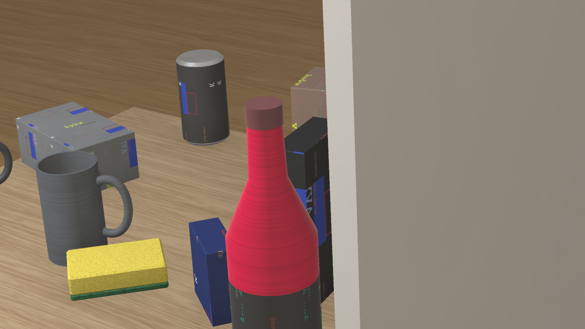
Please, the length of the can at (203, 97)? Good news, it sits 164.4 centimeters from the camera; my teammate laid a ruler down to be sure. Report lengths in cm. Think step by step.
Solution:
Depth = 164.4 cm, as given
Edge pixels: (199, 50), (207, 145)
Size in pixels = sqrt((207 - 199)^2 + (145 - 50)^2) = 95 px
Focal length ≈ 1160 px
Actual size = depth * size in pixels / focal length = 164.4 * 95 / 1160 = 13.5 cm
